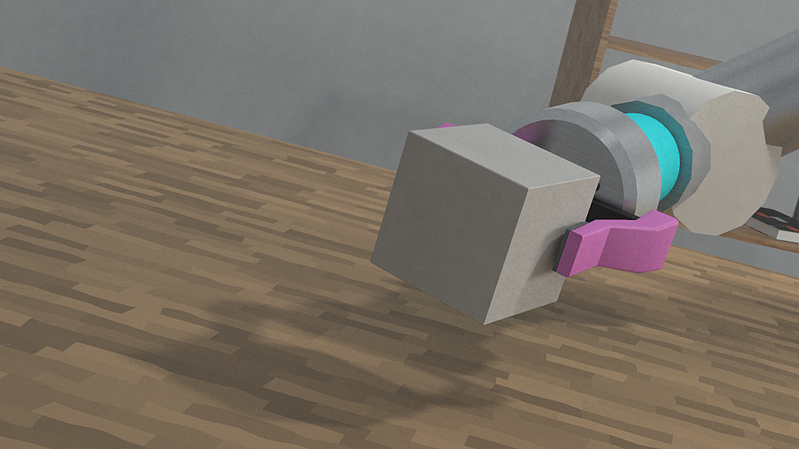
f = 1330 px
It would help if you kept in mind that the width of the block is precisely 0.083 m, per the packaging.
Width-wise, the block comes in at 0.083 m.
